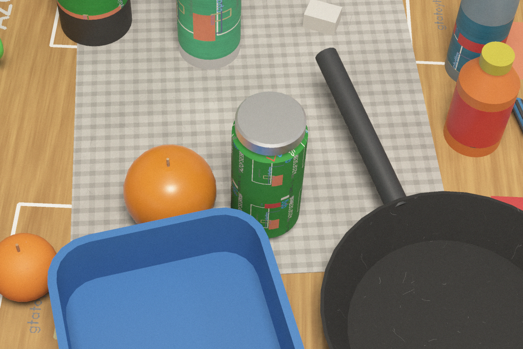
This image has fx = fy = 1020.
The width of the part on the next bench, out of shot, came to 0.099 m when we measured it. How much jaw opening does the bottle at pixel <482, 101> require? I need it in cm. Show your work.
Depth ≈ 95.6 cm
Opposite edges: (455, 88), (512, 109)
Apparent size = √((512 - 455)² + (109 - 88)²) = 61 px
Actual size = depth × apparent size / focal length = 95.6 × 61 / 1020 = 5.7 cm
